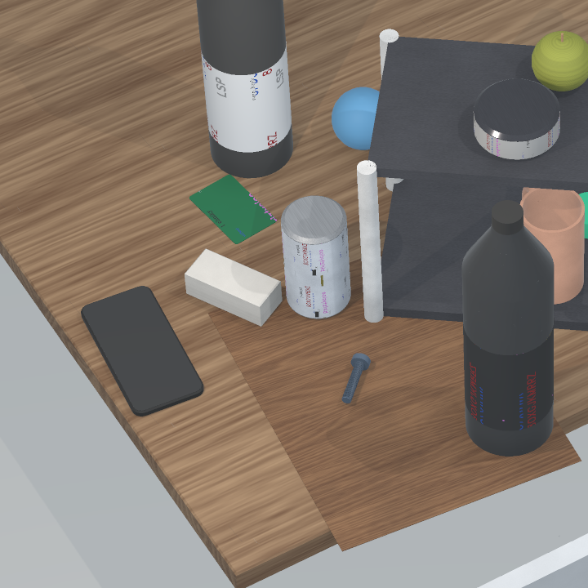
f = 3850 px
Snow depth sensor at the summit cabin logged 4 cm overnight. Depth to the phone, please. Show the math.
Actual span ≈ 7.6 cm
Endpoints: (109, 368), (174, 333)
Apparent span = √((174 - 109)² + (368 - 333)²) = 74 px
Distance = focal length · actual span / apparent span = 3850 · 7.6 / 74 = 395.4 cm
